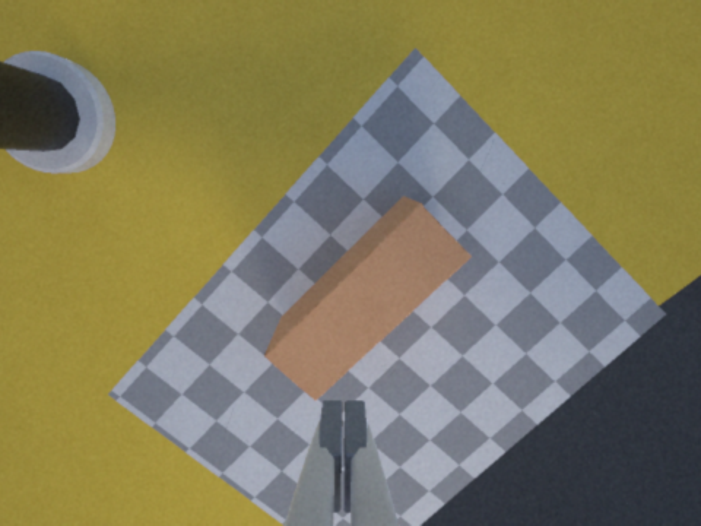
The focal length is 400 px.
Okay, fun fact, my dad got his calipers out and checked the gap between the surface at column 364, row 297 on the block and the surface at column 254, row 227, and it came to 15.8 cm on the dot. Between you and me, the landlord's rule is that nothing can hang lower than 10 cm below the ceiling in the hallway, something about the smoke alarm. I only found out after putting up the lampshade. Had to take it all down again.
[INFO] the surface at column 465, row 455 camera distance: 48.9 cm
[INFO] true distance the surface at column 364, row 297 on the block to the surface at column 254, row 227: 15.8 cm
